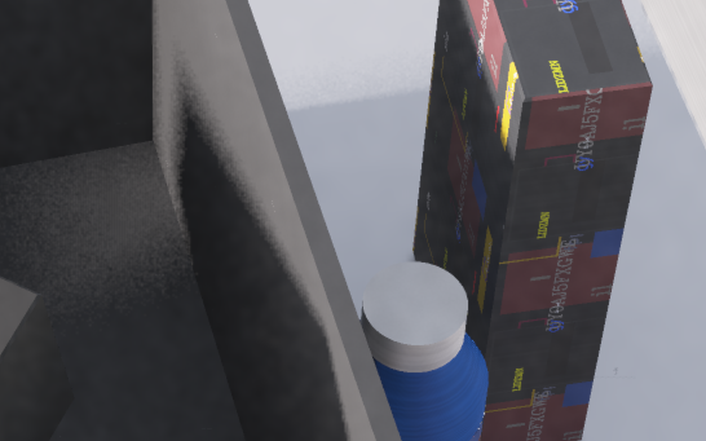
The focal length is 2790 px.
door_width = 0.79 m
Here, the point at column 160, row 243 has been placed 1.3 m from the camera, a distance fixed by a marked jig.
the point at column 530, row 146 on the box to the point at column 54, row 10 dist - 0.28 m
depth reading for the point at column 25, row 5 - 1.25 m
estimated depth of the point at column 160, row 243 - 1.3 m
